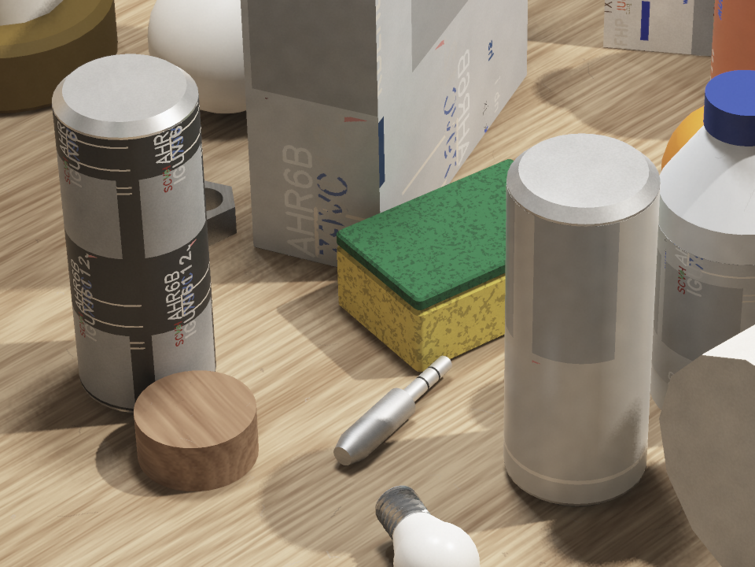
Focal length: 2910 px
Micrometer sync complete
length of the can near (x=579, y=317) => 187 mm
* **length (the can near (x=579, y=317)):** 187 mm
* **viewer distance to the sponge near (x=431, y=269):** 1511 mm
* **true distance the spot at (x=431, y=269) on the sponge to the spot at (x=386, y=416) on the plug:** 88 mm
